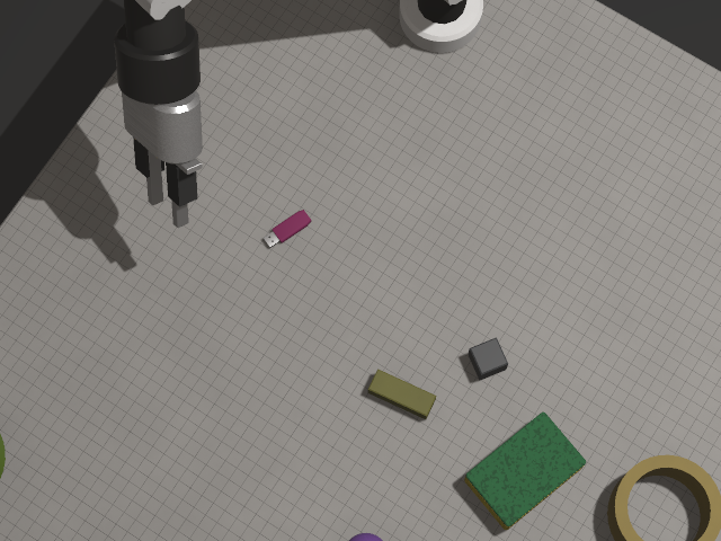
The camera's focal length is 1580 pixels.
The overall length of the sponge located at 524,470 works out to 0.1 m.
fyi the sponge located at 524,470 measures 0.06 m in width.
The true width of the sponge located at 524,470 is 0.06 m.
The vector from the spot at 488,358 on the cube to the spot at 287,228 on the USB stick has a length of 0.23 m.
